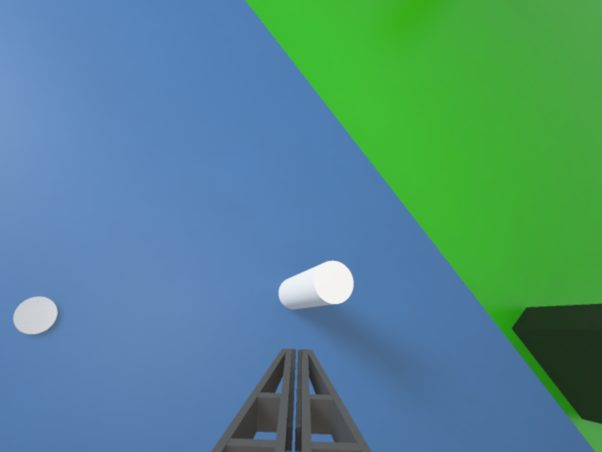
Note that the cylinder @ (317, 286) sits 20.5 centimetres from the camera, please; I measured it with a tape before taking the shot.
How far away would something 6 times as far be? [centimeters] 123 centimetres
